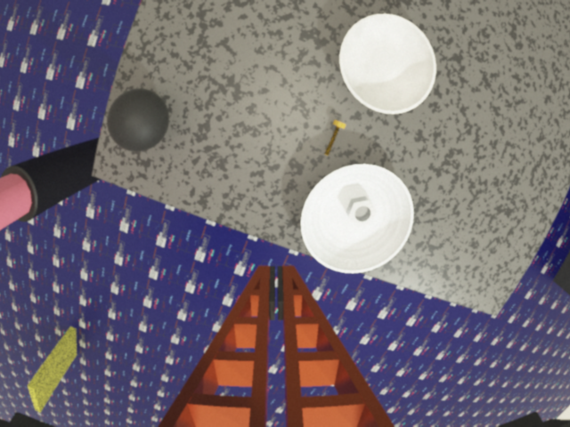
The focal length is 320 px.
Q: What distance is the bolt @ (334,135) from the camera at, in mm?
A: About 359 millimeters
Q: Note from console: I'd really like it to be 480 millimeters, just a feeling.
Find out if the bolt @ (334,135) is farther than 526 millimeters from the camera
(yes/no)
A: No
